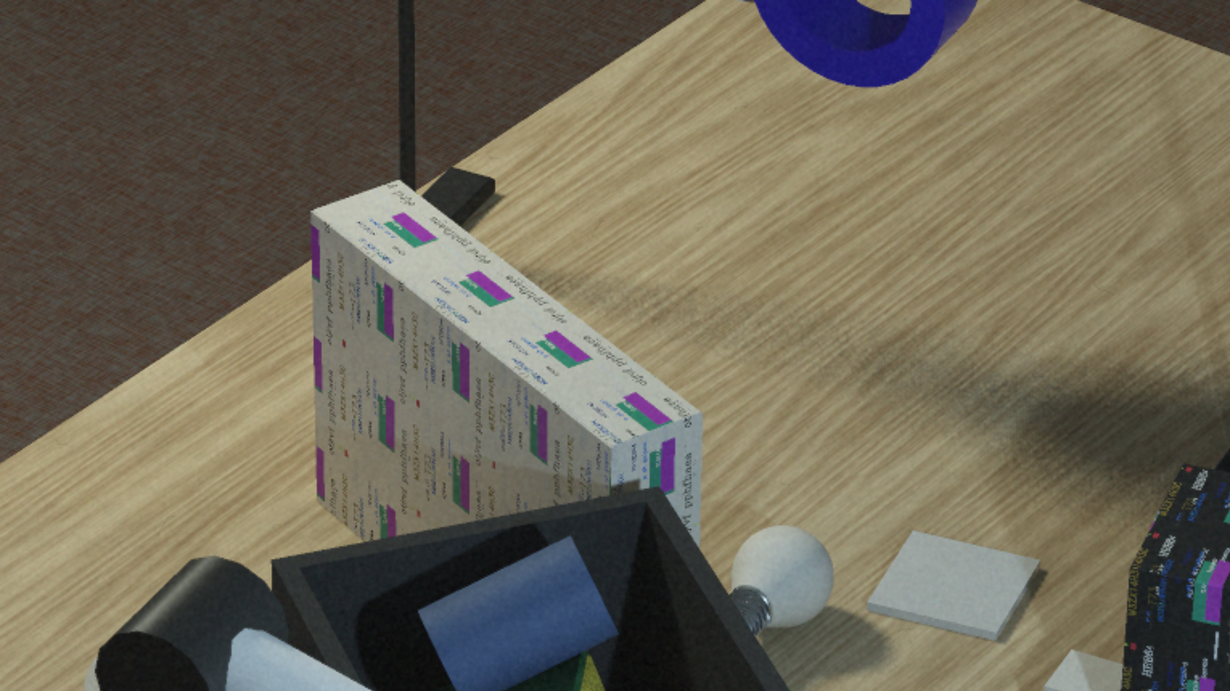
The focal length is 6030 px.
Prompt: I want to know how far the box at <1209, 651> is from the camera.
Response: 298 centimetres.

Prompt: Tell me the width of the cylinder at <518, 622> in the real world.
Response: 5 centimetres.

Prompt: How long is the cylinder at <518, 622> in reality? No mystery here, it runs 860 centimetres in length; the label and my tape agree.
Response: 860 centimetres can't be right. It looks like about 8 centimetres.

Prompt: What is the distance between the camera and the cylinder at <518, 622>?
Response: 288 centimetres.

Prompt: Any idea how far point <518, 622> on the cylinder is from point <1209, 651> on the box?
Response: 35 centimetres.

